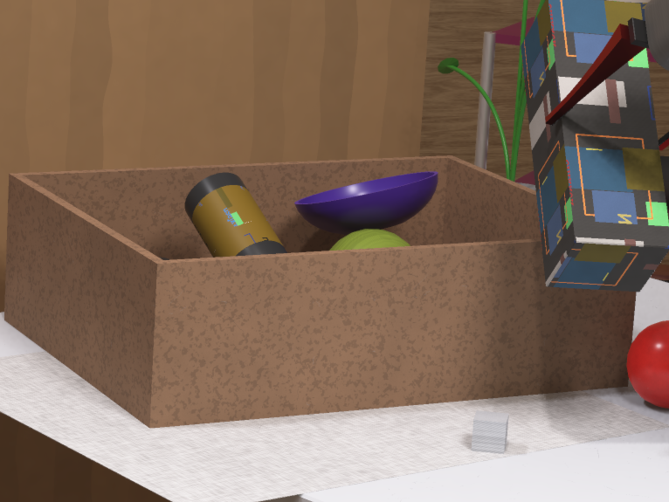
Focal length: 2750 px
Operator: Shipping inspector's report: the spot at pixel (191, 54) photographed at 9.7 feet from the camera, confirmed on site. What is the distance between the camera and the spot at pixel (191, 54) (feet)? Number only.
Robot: 9.7
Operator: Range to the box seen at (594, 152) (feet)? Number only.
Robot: 7.5
